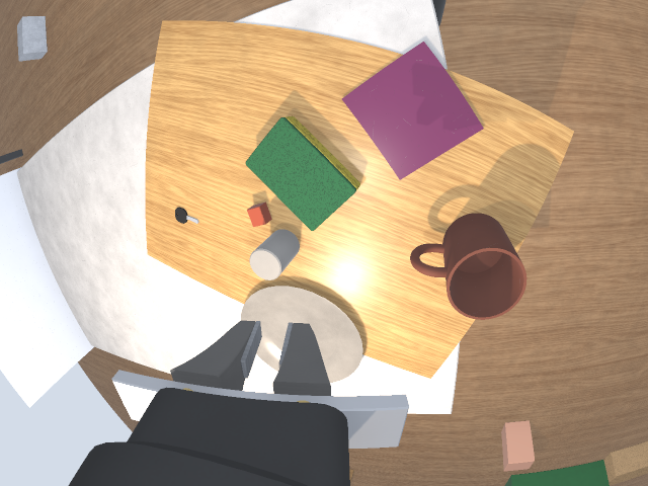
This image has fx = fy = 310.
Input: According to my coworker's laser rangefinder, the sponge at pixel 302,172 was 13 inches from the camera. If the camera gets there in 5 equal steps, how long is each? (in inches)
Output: 2.6 inches.
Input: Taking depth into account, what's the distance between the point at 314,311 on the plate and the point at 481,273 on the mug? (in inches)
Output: 9.2 inches.
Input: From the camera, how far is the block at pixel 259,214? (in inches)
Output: 15 inches.
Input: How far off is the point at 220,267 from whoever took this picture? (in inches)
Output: 18.5 inches.
